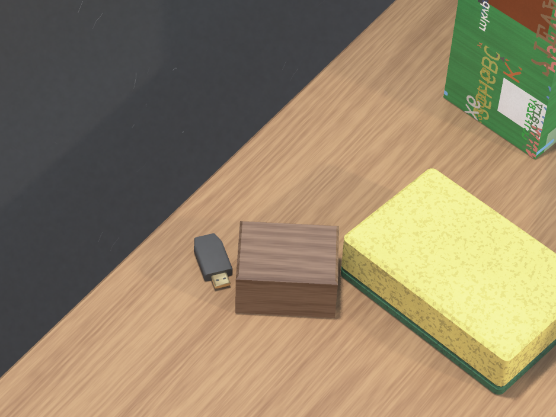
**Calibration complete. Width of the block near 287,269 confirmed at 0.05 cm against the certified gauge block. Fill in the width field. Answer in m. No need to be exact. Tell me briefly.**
Roughly 0.05 m. The 0.05 cm figure must have the wrong number or unit.

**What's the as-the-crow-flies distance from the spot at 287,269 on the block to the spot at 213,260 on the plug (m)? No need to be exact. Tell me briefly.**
Around 0.05 m, point to point.

